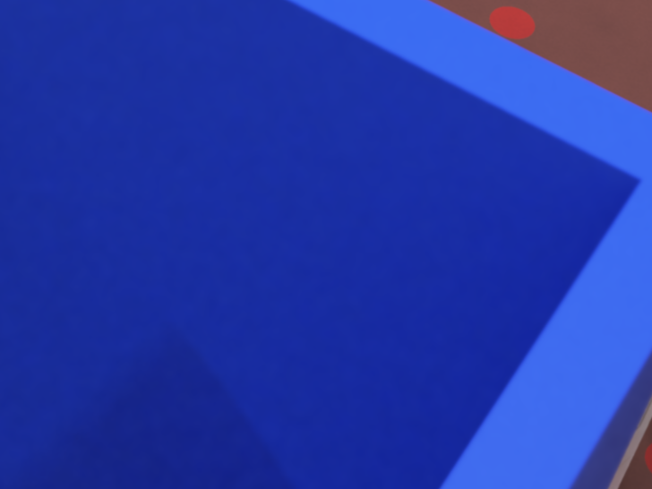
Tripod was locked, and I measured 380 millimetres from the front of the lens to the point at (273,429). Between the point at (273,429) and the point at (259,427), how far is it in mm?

Approx. 3 millimetres

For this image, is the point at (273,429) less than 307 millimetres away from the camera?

Nope

